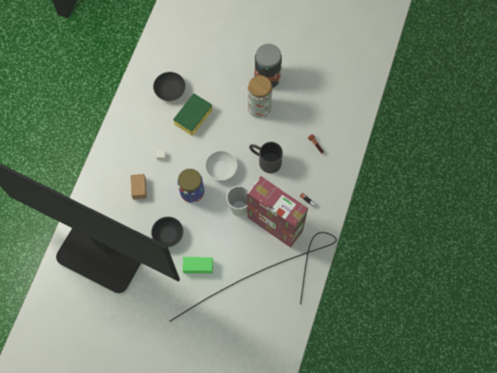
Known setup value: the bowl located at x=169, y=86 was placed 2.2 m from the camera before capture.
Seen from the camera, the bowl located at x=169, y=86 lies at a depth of 2.2 m.
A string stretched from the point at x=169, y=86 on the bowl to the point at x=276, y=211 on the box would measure 0.58 m.
